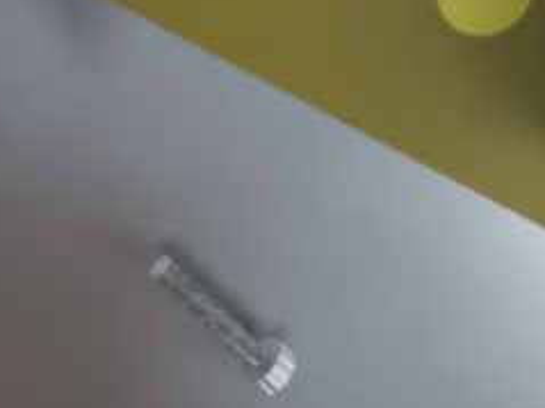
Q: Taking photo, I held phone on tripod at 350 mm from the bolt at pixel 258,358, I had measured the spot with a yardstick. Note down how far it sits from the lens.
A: 350 mm
